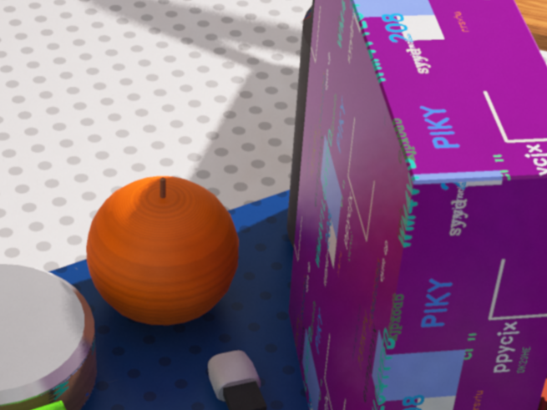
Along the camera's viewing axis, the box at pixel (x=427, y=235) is 15.6 inches out.
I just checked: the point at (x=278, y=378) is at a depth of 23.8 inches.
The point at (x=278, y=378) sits 23.8 inches from the camera.
